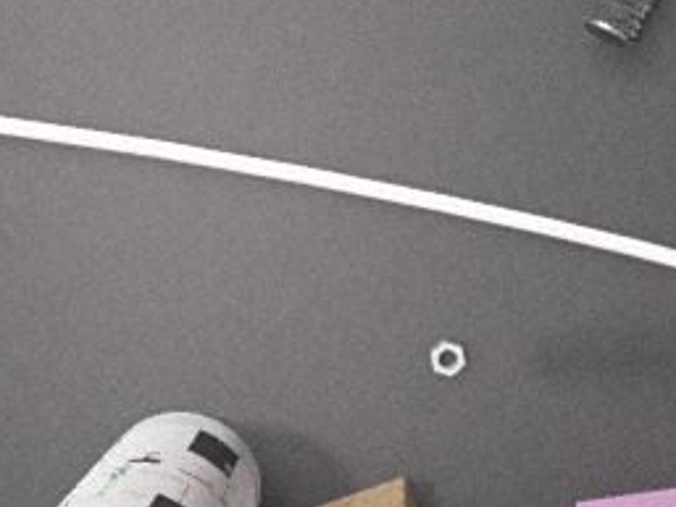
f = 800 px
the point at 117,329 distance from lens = 34.1 centimetres
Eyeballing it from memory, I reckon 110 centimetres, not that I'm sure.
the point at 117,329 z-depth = 34.1 centimetres
